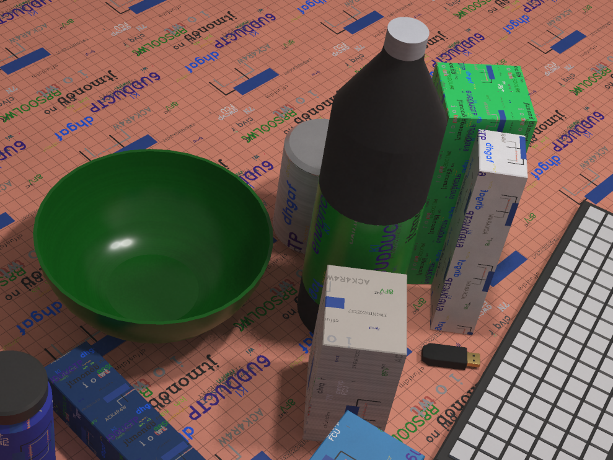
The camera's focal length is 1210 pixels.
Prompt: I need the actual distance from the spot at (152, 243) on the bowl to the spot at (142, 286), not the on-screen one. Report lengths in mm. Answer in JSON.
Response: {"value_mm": 49}

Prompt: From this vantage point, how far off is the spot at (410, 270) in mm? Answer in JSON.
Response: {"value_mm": 1096}

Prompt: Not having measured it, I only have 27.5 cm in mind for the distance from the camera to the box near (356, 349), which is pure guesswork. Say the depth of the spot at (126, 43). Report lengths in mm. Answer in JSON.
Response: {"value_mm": 1295}

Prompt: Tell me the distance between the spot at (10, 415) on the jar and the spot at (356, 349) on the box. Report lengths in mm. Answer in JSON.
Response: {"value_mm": 249}

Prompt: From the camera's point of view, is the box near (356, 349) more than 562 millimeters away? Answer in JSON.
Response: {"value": true}

